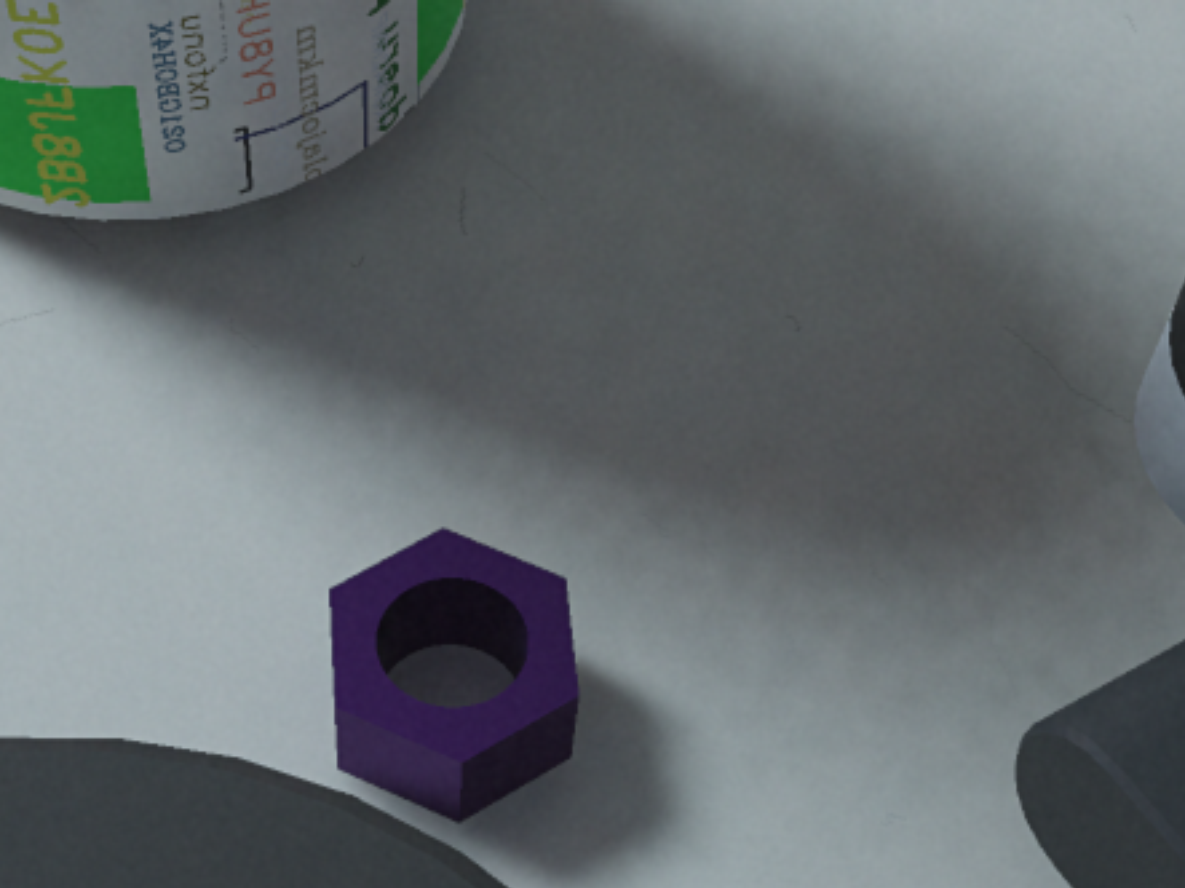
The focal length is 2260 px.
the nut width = 0.026 m.
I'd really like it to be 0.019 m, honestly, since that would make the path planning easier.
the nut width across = 0.026 m.
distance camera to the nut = 0.249 m.
